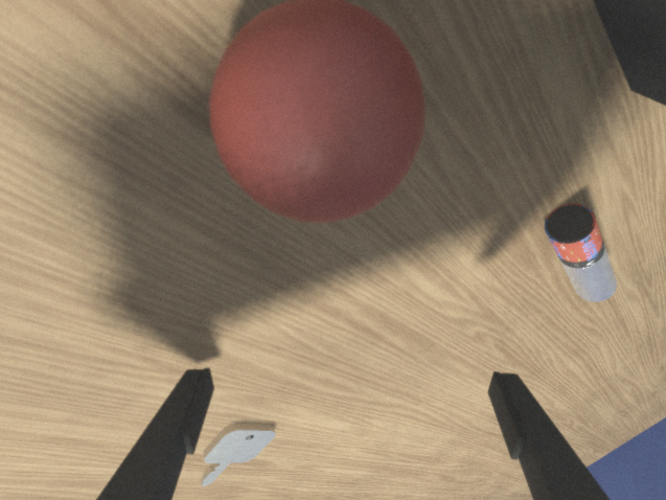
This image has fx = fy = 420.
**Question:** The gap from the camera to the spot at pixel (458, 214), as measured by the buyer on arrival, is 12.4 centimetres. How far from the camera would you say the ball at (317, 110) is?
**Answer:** 5.3 centimetres

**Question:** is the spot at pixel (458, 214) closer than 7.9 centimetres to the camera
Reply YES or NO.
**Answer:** NO

